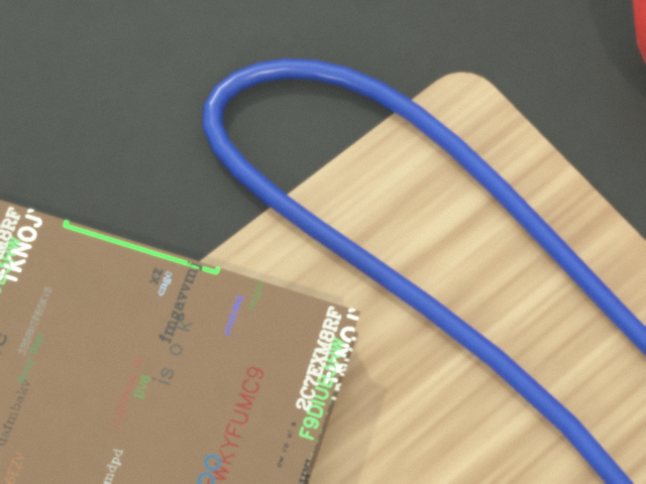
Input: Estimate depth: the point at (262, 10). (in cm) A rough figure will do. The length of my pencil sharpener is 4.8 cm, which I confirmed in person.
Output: about 42 cm
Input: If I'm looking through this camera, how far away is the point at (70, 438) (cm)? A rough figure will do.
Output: about 35 cm
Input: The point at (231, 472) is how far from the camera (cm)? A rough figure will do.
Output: about 35 cm
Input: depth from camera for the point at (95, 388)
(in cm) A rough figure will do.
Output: about 35 cm
